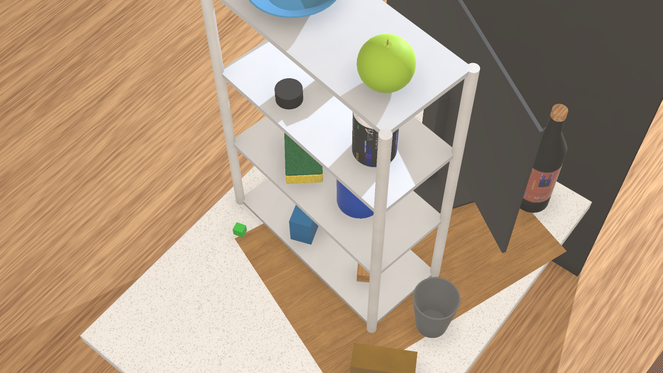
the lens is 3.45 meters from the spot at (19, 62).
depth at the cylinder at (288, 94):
1.73 meters
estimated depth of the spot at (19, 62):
3.45 meters
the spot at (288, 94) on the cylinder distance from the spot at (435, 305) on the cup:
0.63 meters
